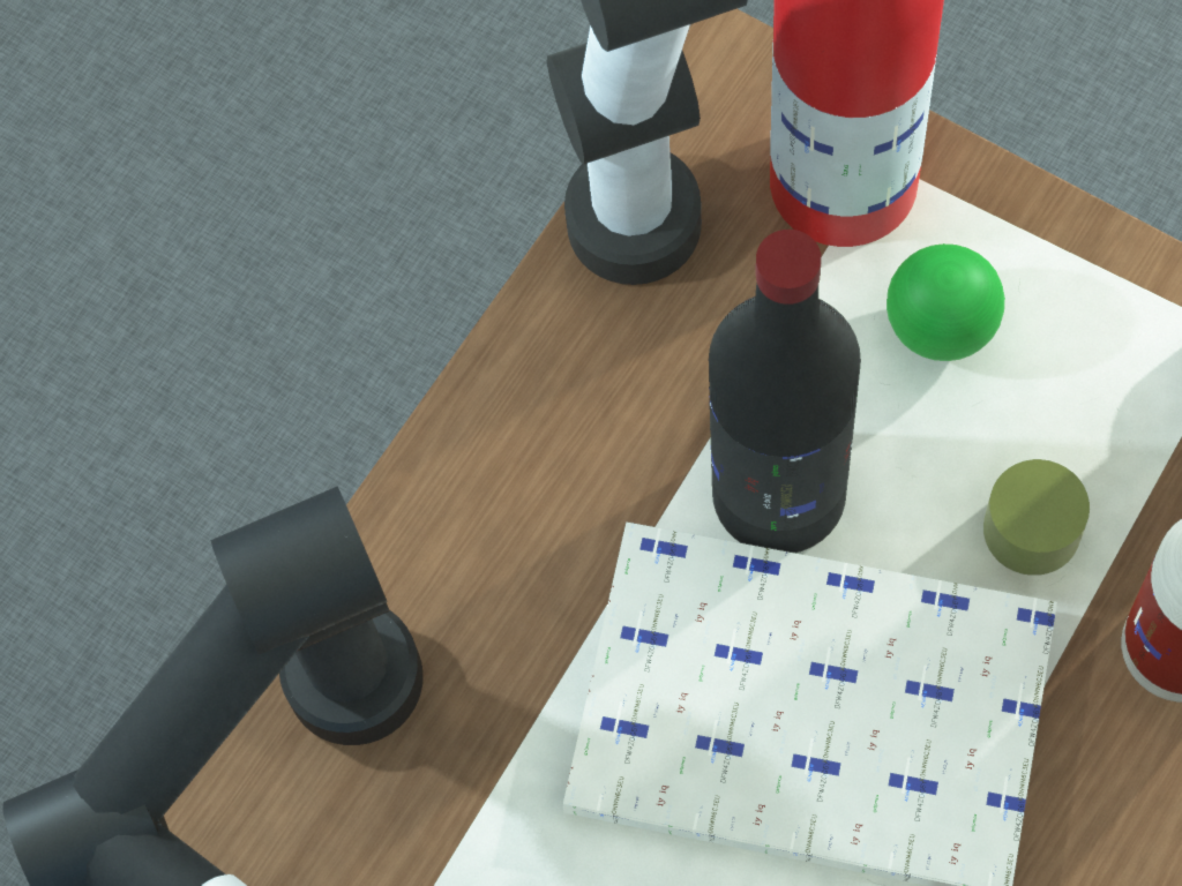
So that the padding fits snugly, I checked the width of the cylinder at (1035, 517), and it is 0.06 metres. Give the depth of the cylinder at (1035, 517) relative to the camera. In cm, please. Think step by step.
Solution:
True size = 6.0 cm (your figure)
Opposite edges: (988, 501), (1082, 532)
Apparent size = √((1082 − 988)² + (532 − 501)²) = 99 px
Focal length ≈ 2560 px
Depth = focal length × true size / apparent size = 2560 × 6.0 / 99 = 155.2 cm
